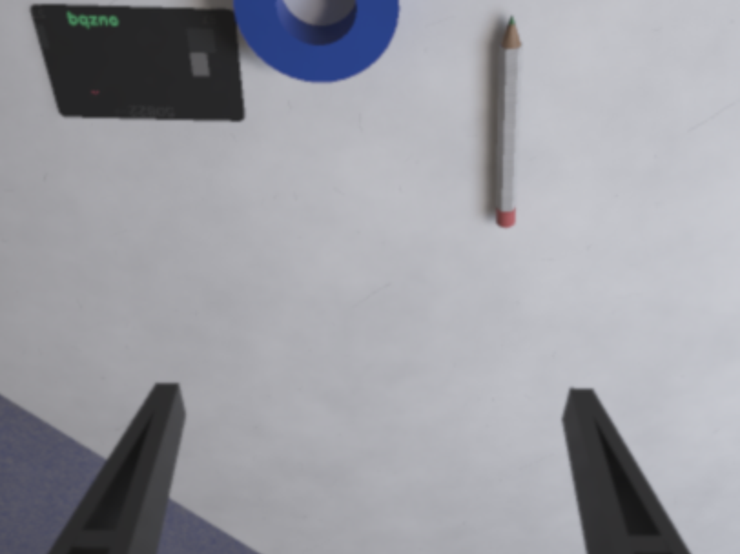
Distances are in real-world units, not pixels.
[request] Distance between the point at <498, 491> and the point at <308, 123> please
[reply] 333 millimetres
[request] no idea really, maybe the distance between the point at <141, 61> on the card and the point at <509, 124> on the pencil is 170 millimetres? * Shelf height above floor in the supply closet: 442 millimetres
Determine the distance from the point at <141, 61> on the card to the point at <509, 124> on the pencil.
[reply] 167 millimetres
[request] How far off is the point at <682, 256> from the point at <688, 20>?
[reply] 136 millimetres
